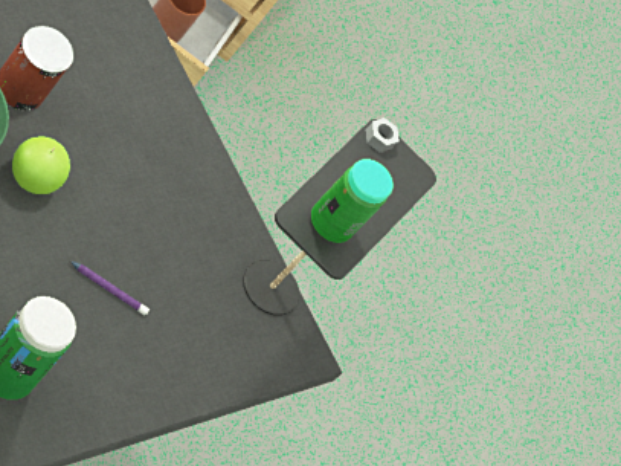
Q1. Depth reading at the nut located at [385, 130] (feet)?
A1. It's 12.2 ft away.

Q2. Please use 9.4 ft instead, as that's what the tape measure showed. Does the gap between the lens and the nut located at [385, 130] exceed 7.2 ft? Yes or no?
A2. Yes.

